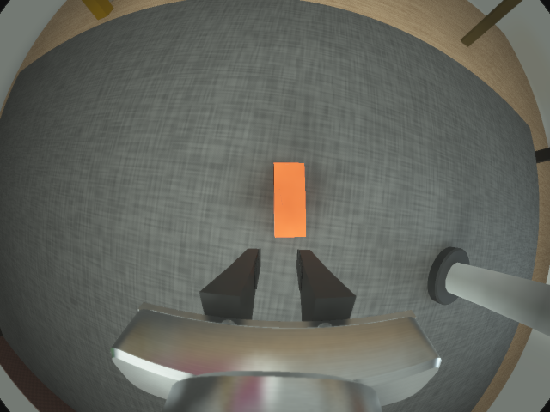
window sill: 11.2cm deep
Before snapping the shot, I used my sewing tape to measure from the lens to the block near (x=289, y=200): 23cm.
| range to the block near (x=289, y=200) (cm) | 23 |
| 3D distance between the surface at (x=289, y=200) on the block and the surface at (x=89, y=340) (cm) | 46.6 |
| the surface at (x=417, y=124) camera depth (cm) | 27.1 |
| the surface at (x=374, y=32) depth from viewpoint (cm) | 27.9 |
